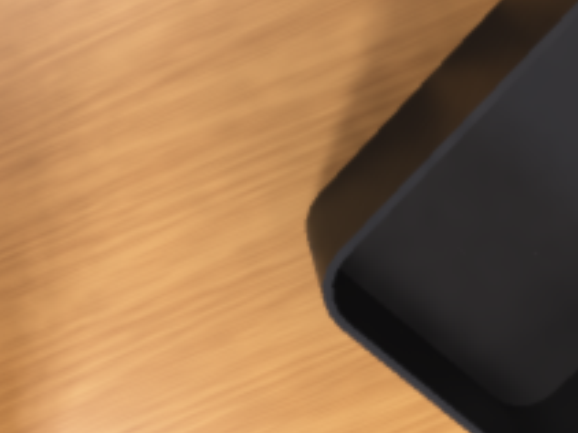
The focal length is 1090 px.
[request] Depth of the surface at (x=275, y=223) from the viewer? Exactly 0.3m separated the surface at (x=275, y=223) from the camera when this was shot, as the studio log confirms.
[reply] 0.3m
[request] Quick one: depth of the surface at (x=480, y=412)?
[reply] Around 0.292m
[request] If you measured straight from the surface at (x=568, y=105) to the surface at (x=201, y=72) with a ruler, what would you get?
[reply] Around 0.098m
